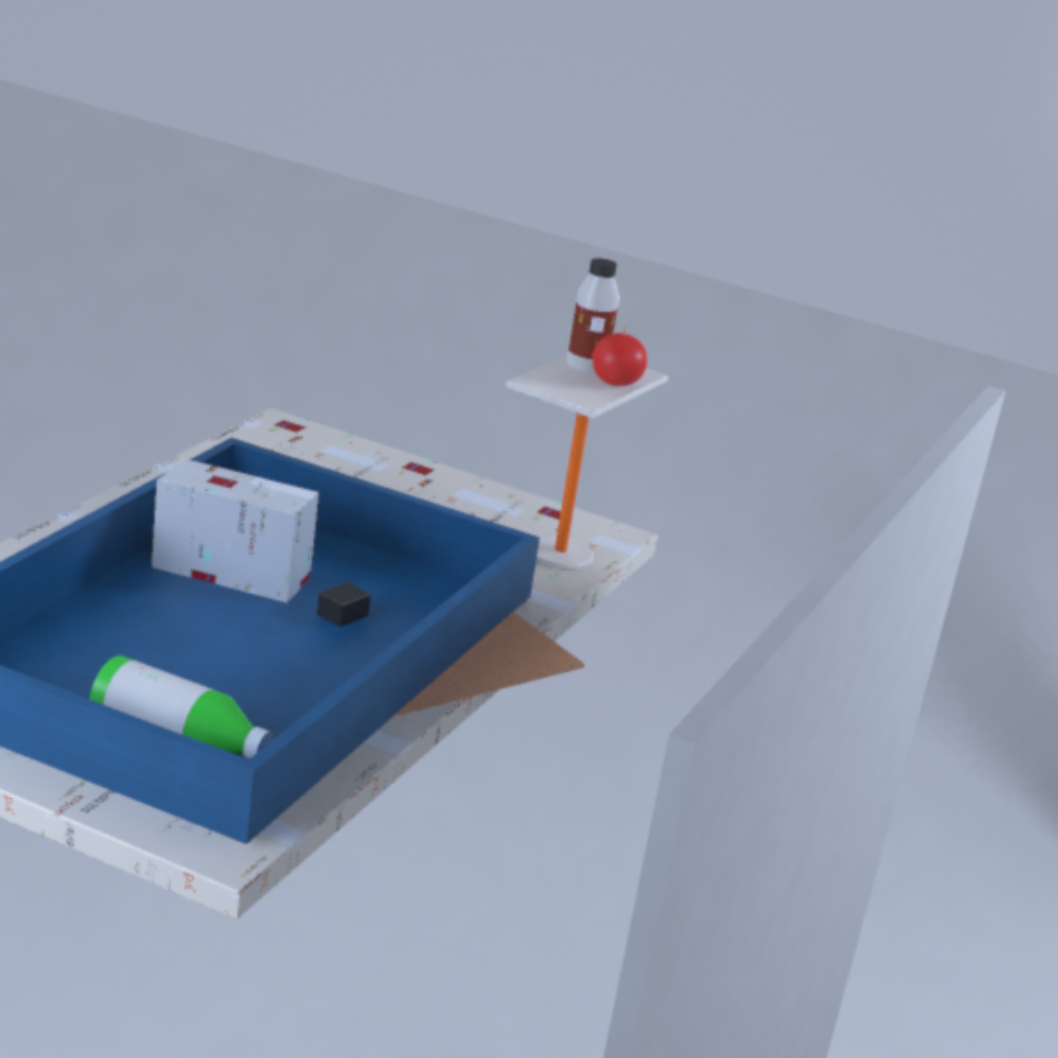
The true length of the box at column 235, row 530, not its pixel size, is 0.17 metres.
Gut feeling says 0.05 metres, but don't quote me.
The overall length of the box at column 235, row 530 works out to 0.17 metres.
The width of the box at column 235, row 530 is 0.12 metres.
